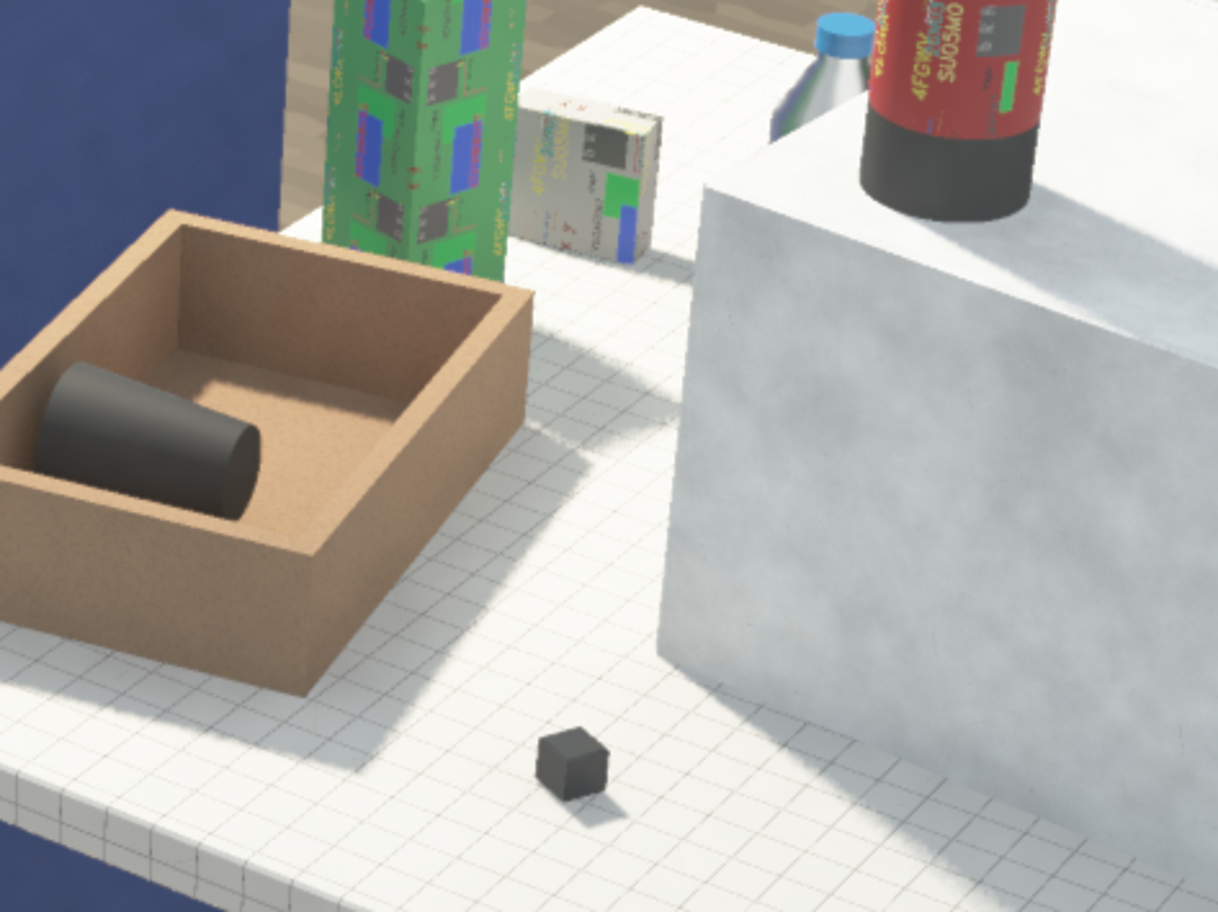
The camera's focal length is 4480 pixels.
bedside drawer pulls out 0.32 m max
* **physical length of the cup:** 0.1 m
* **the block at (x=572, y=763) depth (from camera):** 2 m
